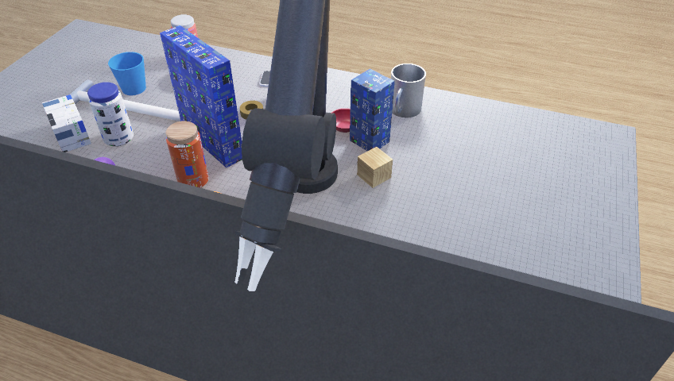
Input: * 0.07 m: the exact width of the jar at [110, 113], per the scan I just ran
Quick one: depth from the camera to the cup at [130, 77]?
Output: 1.51 m
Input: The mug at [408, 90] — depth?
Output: 1.43 m
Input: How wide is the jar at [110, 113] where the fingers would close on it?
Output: 0.07 m
